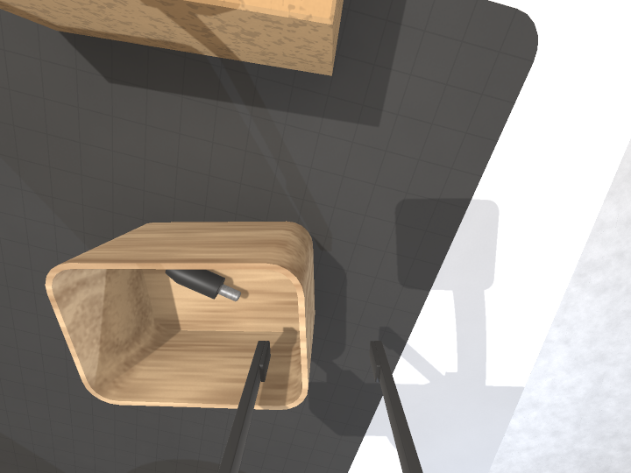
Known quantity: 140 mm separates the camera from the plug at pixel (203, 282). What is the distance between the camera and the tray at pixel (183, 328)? 164 mm.
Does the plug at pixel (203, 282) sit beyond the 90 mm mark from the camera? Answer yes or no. Yes.
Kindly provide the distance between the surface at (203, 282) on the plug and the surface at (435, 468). 212 mm.
